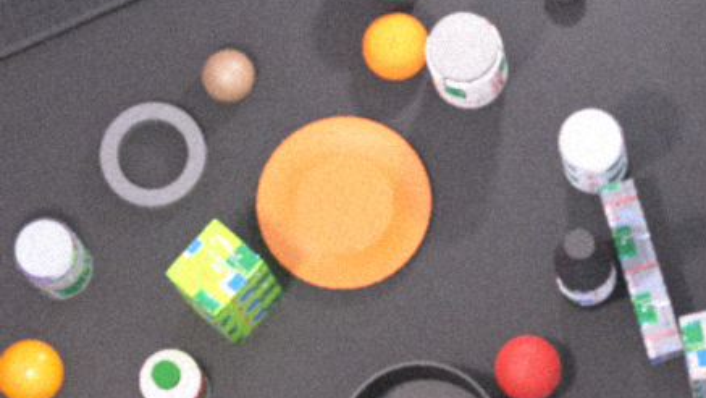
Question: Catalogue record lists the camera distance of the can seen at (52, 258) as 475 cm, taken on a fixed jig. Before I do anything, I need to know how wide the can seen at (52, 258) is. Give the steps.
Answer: Depth ~ 475.0 cm (from the question)
Endpoints: (30, 281), (74, 236)
Span in pixels = sqrt((74 - 30)**2 + (281 - 236)**2) = 63 px
Focal length ~ 4630 px
Real span = depth * span in pixels / focal length = 475.0 * 63 / 4630 = 6.5 cm
